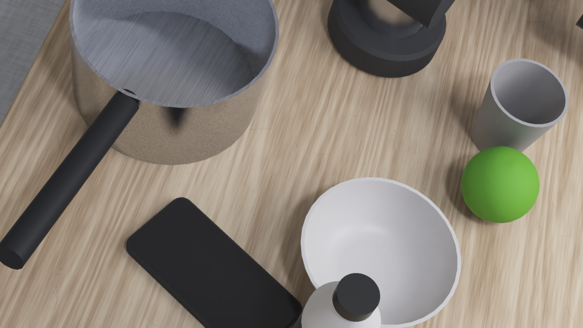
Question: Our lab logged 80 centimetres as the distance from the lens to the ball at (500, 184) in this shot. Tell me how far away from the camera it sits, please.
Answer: 80 centimetres

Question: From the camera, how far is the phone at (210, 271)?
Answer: 76.9 centimetres

